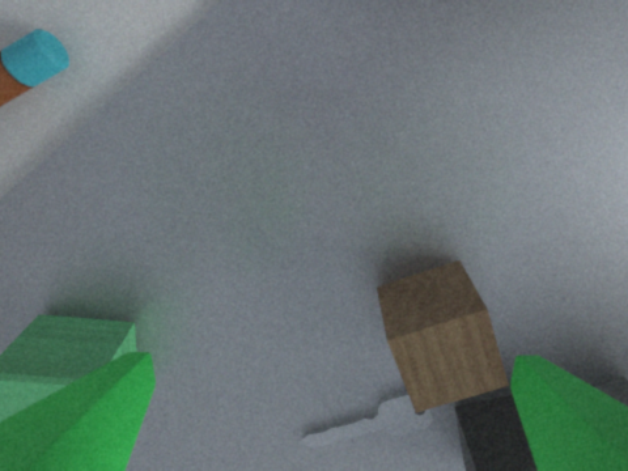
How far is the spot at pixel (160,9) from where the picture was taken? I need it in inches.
4.9
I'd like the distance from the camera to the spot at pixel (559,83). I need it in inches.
5
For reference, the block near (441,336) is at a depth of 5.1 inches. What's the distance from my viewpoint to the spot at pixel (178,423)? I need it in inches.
7.2
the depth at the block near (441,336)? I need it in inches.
5.1
